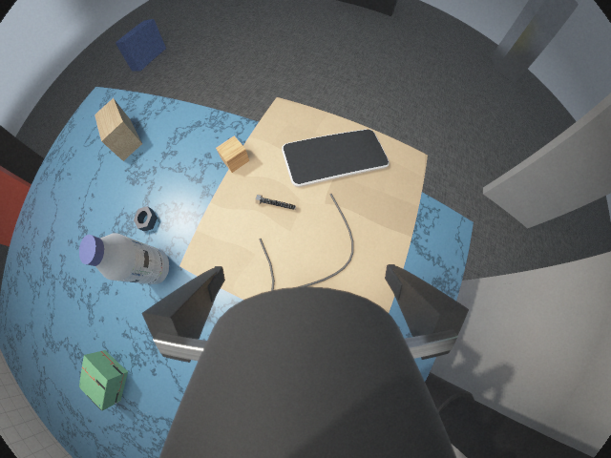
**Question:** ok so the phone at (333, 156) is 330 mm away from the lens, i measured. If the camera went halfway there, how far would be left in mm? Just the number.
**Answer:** 165

